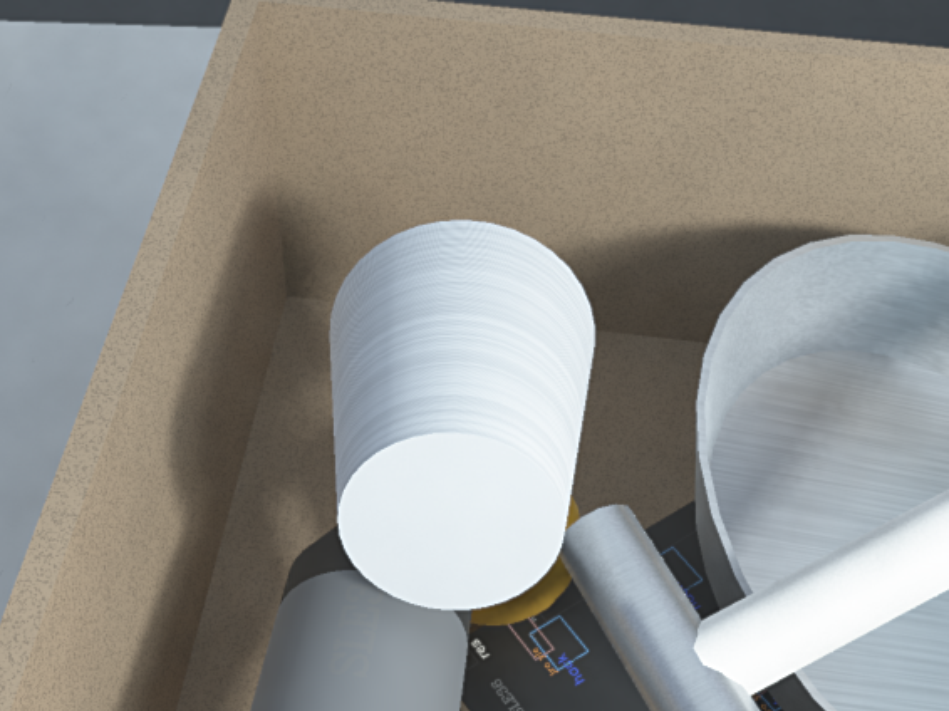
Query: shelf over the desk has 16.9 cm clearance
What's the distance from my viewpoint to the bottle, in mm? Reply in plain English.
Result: I'd estimate 367 millimetres.
